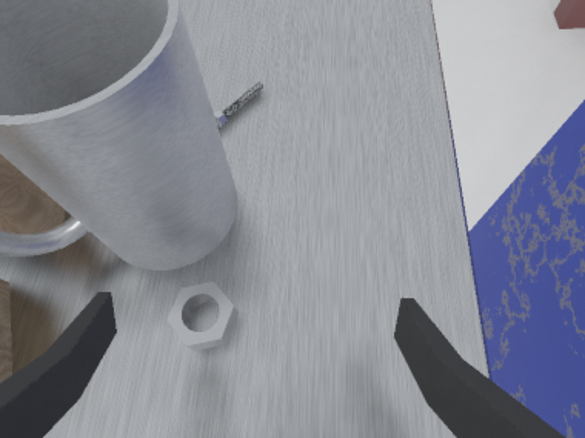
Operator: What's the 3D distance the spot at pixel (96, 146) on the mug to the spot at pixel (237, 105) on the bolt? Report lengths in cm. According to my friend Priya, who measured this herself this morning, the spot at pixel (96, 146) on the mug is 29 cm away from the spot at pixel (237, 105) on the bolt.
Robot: 29
